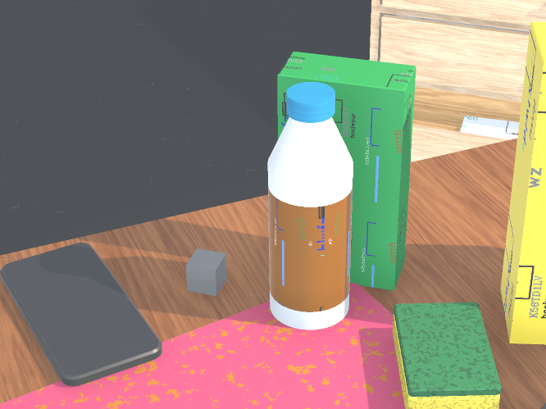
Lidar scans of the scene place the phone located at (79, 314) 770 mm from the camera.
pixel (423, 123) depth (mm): 2109
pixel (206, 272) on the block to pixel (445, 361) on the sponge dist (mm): 180
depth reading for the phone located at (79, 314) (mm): 770
